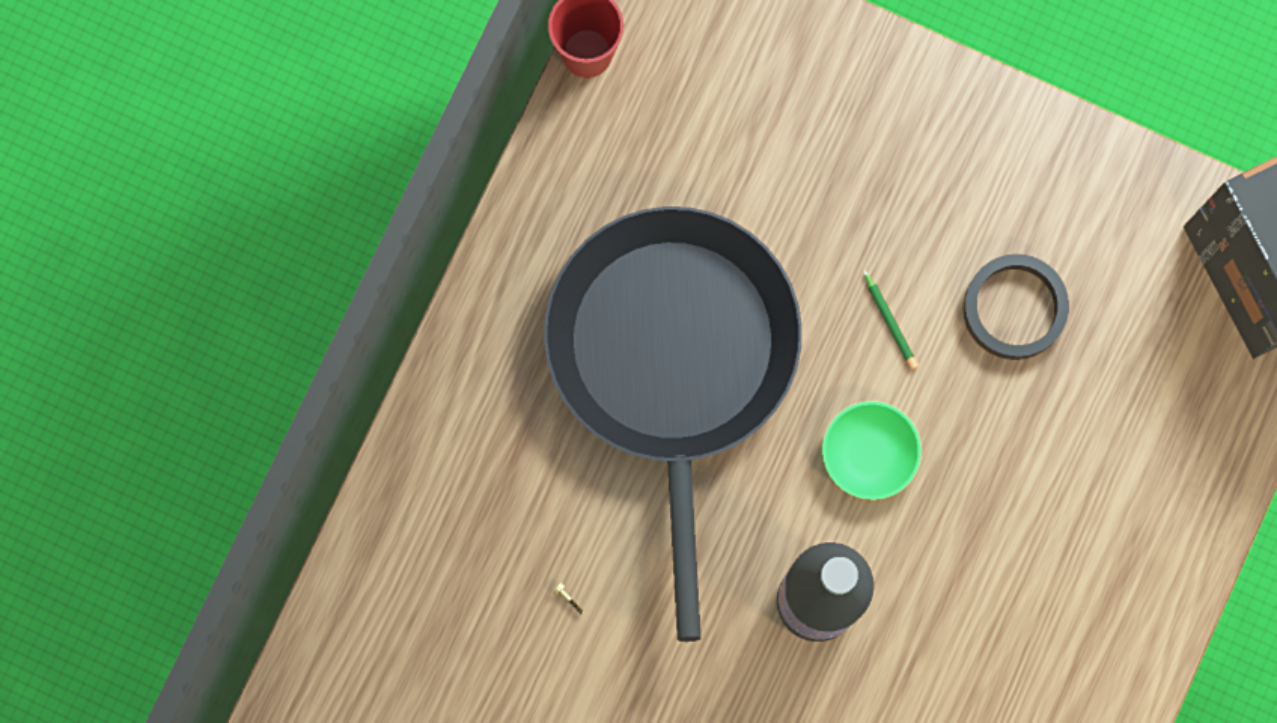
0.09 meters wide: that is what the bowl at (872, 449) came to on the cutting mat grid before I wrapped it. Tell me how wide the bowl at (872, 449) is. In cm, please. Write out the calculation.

Physical size = 9.0 cm (your figure)
There's nothing to calculate: the width is 9.0 cm.
